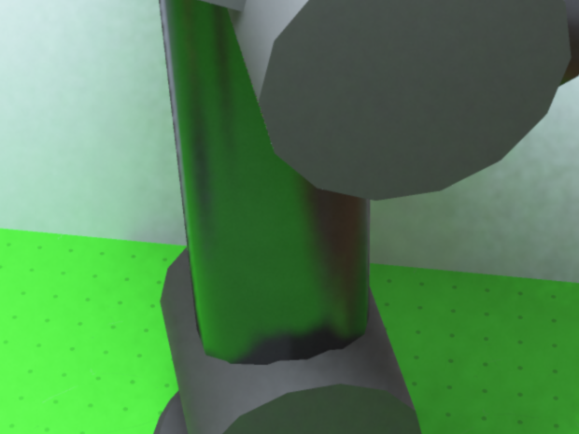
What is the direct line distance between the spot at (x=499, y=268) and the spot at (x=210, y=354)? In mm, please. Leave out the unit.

266

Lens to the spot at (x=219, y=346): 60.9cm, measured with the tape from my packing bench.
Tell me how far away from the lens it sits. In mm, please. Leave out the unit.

609

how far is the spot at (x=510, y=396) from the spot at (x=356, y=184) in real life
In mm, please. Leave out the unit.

336

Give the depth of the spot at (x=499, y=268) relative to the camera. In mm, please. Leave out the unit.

833

